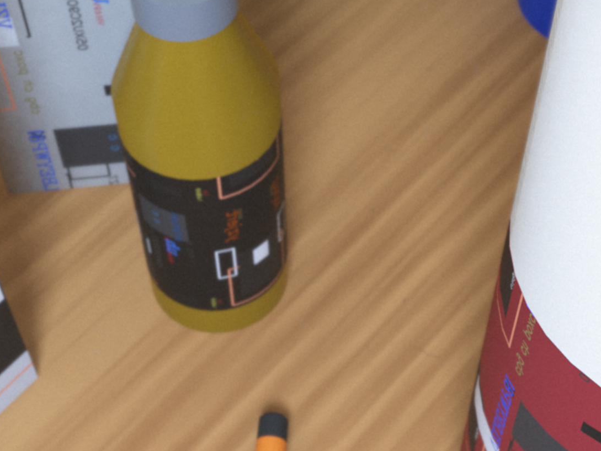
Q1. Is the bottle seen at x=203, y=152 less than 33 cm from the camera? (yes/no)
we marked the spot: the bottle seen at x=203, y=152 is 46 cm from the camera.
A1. no

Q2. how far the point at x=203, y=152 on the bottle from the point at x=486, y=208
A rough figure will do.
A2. approximately 20 cm

